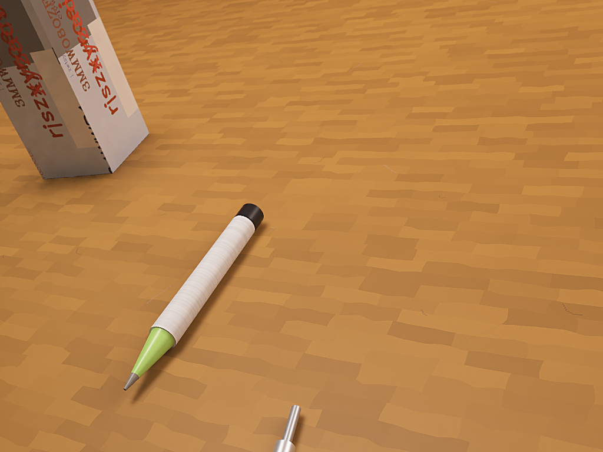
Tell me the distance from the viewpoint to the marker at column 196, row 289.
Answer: Approx. 319 millimeters.
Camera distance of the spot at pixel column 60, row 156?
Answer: Approx. 493 millimeters.
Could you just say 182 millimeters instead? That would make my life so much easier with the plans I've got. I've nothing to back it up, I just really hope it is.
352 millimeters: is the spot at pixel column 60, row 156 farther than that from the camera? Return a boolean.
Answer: True
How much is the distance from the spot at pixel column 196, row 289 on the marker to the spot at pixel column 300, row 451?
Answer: Approx. 108 millimeters.
